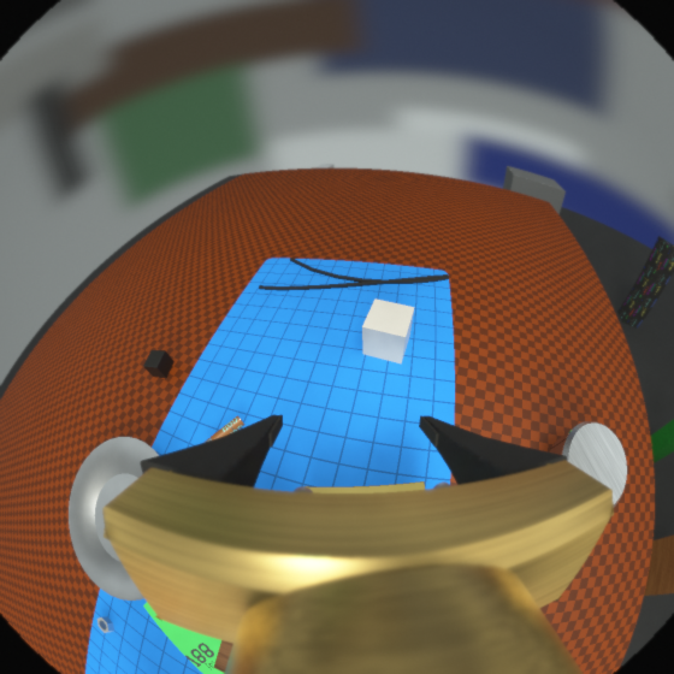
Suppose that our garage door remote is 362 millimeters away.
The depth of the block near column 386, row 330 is 233 millimeters.
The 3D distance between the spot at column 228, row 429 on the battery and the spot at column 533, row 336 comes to 339 millimeters.
